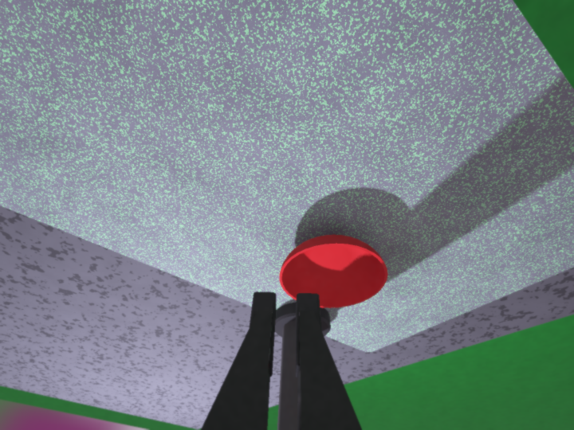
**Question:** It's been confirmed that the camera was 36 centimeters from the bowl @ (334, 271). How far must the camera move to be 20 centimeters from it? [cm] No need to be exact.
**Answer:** 16

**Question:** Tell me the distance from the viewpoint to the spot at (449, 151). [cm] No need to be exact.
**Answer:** 25

